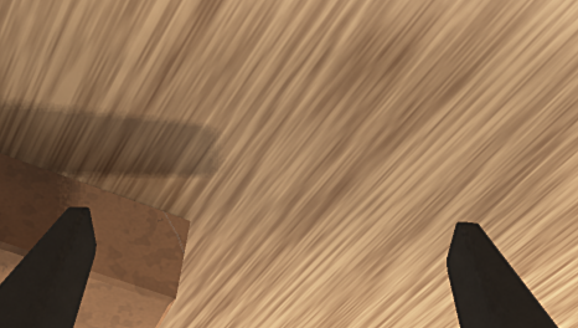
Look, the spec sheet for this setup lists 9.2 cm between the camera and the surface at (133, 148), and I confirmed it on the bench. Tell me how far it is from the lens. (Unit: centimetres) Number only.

9.2

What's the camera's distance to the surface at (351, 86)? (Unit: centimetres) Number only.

8.5

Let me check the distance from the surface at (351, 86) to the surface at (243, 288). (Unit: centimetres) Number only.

4.3

